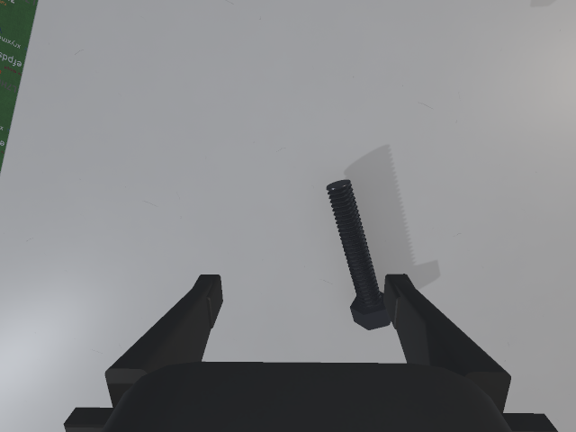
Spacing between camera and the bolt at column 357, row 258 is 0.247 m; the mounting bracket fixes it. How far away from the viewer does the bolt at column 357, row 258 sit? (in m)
0.247m
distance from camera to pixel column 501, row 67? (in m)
0.227m
